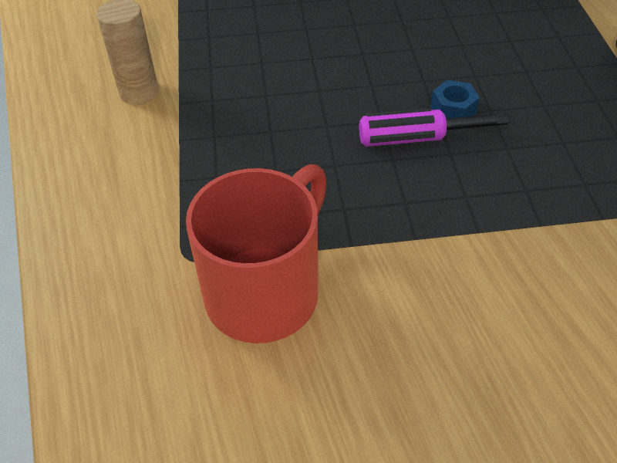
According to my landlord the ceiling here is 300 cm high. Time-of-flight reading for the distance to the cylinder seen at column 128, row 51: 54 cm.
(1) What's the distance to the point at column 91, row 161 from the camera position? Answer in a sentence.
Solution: Along the camera's viewing axis, the point at column 91, row 161 is 53.8 cm out.
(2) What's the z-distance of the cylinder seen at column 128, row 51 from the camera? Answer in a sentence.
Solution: The range from the camera to the cylinder seen at column 128, row 51 is 54 cm.
